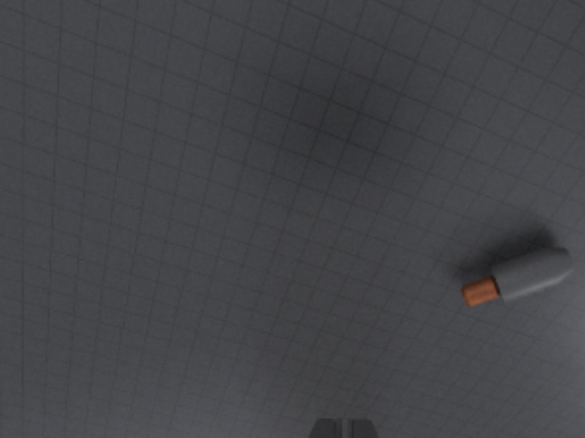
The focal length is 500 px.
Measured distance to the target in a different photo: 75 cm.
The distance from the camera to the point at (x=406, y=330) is 22 cm.
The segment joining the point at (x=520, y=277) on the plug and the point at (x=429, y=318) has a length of 5 cm.
